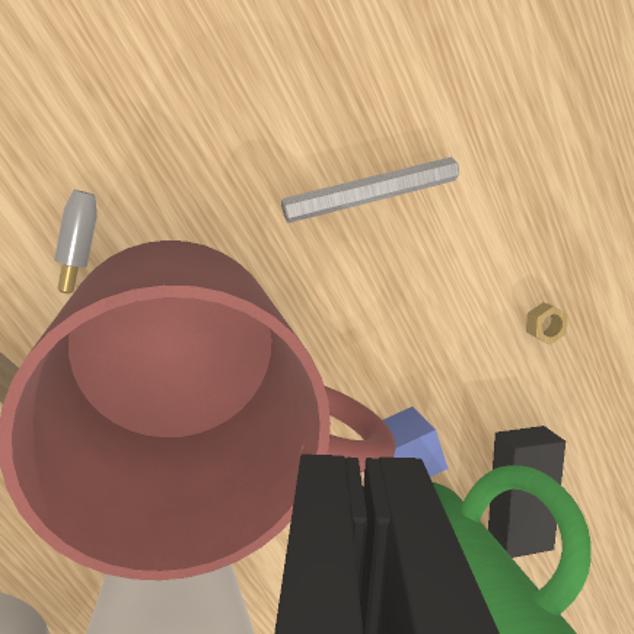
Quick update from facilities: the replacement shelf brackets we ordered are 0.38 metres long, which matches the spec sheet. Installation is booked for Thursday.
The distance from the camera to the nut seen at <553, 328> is 0.27 metres.
